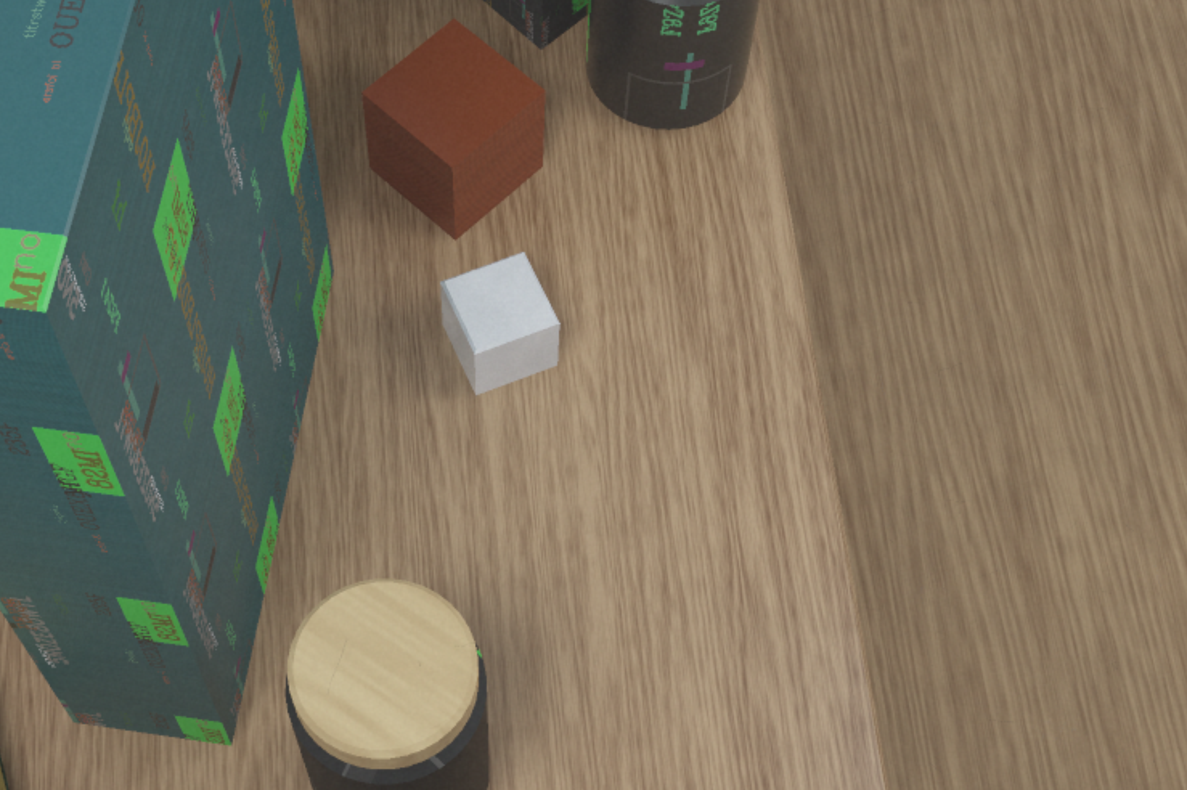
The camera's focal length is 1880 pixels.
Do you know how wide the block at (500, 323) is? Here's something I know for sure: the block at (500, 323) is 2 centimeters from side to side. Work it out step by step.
True size = 2.0 cm (given)
Answer: 2.0 cm
